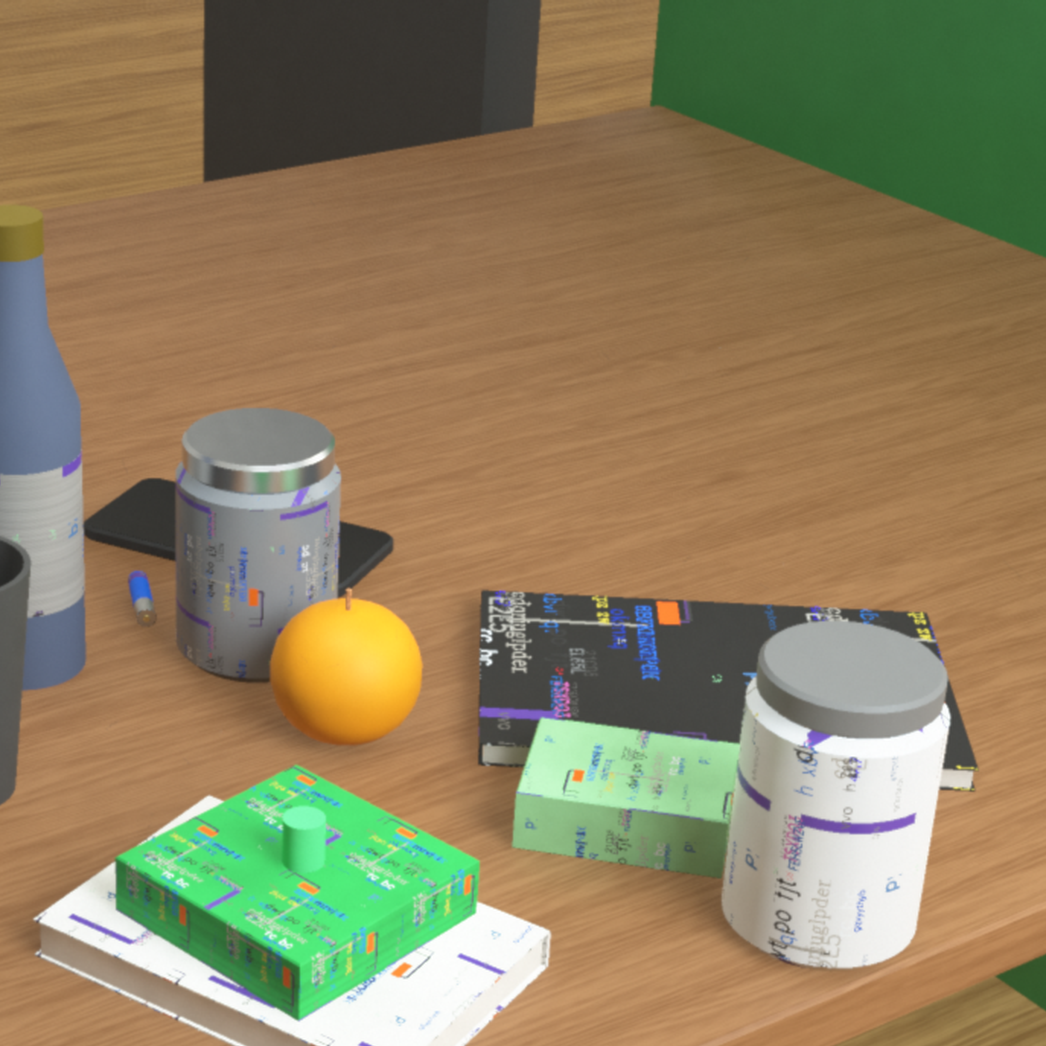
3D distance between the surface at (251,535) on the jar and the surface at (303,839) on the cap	23.2 centimetres
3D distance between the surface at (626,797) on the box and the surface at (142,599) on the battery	31.1 centimetres
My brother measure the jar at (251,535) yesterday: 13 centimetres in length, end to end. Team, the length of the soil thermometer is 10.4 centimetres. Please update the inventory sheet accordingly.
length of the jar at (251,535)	13 centimetres
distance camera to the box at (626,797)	104.8 centimetres
